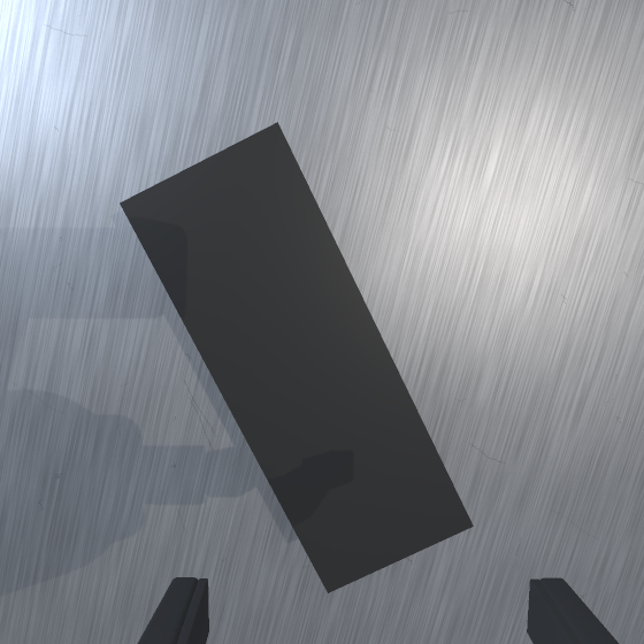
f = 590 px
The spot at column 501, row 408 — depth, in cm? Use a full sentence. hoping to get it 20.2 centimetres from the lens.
Measured from the camera, the spot at column 501, row 408 is 24.1 centimetres away.

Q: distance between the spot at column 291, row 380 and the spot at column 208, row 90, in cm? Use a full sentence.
A straight line from the spot at column 291, row 380 to the spot at column 208, row 90 would be 11.5 centimetres long.

